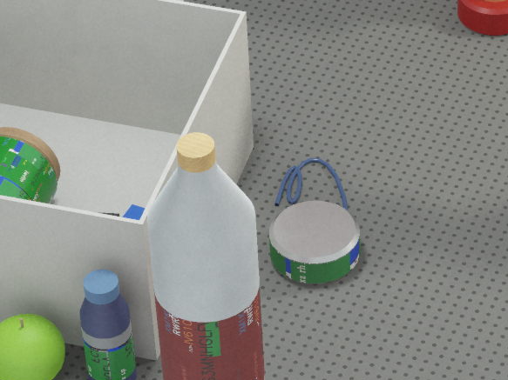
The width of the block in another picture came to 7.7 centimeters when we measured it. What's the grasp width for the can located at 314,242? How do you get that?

Distance ≈ 210.1 cm
Edges: (269, 242), (359, 242)
Size in pixels = 359 - 269 = 90 px
Focal length ≈ 2260 px
Actual size = distance * size in pixels / focal length = 210.1 * 90 / 2260 = 8.4 cm
